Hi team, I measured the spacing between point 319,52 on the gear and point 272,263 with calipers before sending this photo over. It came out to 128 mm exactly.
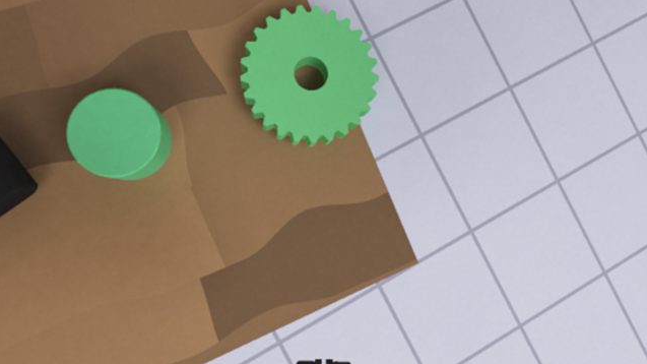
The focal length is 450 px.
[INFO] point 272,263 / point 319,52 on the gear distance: 128 mm.
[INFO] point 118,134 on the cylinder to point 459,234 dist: 209 mm.
